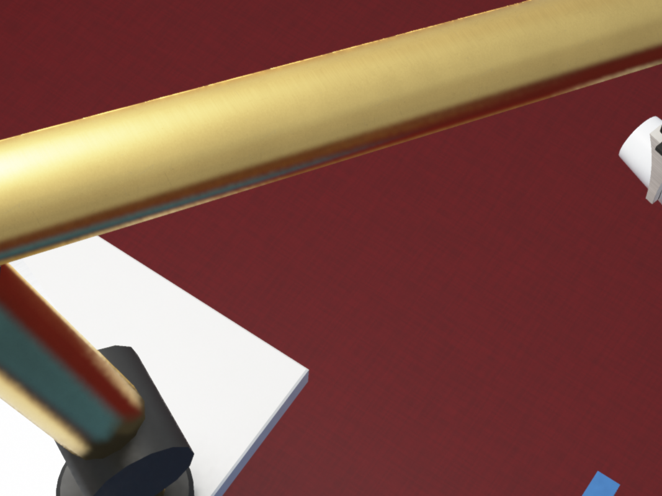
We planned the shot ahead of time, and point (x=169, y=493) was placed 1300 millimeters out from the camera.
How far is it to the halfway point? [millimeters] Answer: 650 millimeters.
